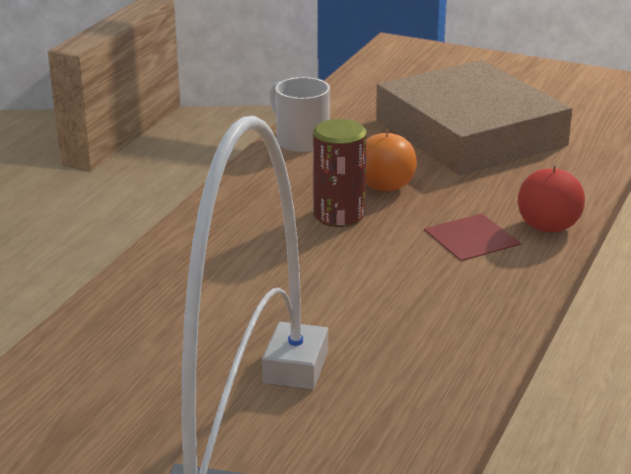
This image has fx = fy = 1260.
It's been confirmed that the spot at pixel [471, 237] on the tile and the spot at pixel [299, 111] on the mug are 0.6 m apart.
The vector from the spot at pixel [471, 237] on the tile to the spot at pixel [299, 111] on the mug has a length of 0.6 m.
